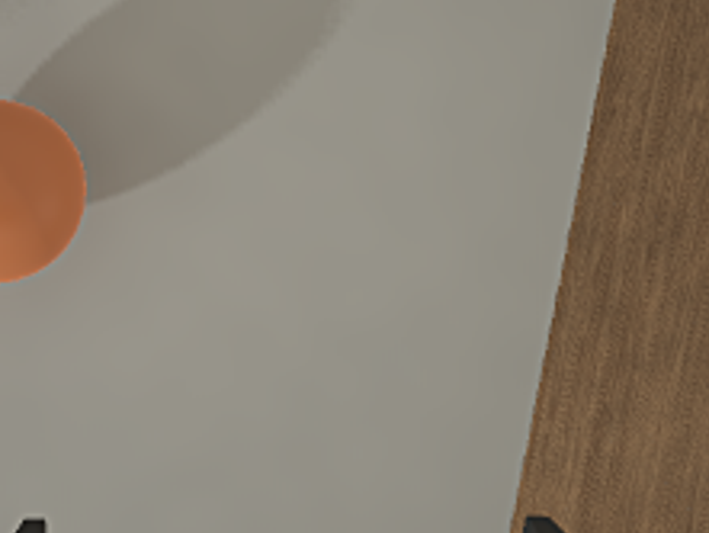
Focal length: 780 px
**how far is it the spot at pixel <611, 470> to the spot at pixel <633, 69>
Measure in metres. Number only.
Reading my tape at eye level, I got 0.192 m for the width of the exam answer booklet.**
0.473

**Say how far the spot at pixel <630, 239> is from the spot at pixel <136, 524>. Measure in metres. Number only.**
0.88

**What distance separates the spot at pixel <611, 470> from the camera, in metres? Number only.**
1.059

